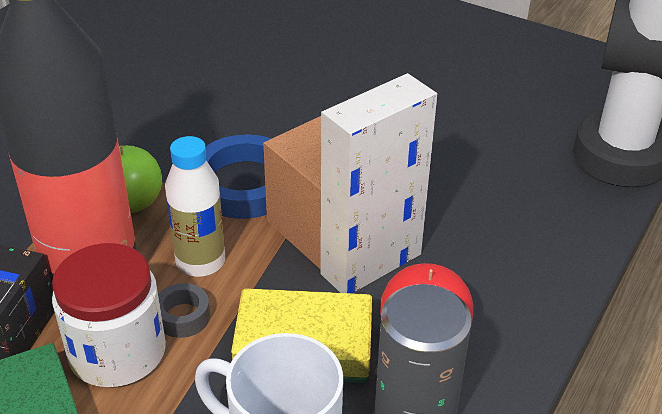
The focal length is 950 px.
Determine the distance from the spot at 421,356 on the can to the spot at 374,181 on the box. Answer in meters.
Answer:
0.181 metres
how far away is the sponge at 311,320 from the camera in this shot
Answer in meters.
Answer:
0.81 metres
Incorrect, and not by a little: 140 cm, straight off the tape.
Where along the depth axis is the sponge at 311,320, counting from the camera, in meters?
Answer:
1.4 metres
